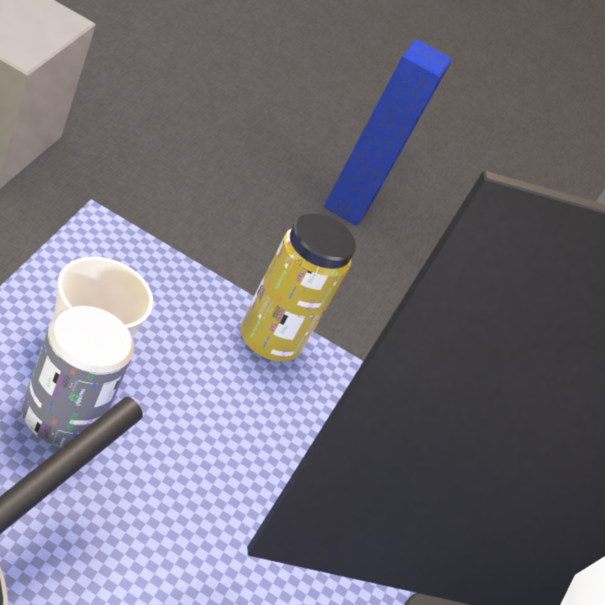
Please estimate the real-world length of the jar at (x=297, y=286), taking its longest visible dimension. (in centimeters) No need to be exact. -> 15
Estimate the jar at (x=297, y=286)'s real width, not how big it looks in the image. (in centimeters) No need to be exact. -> 7
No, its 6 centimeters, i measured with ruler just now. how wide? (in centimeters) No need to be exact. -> 6
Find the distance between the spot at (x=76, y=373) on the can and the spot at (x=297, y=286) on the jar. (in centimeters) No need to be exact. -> 24
